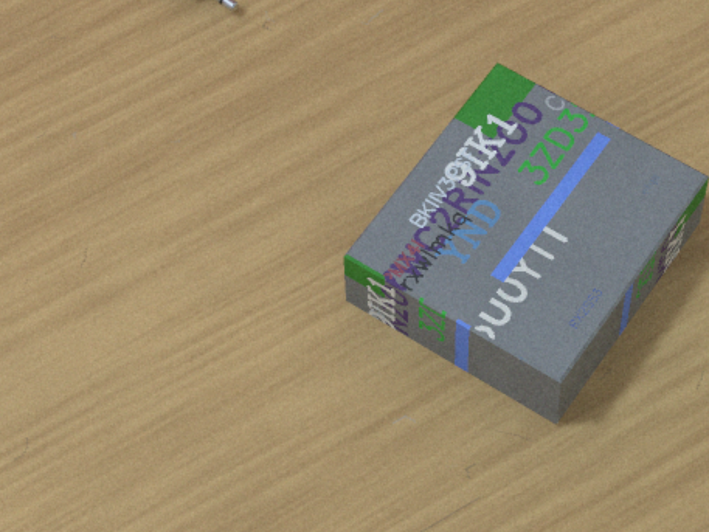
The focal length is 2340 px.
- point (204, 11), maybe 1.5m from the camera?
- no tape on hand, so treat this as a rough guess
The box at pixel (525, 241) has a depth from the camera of 0.64m.
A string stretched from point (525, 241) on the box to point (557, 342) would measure 0.03m.
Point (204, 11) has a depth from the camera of 0.72m.
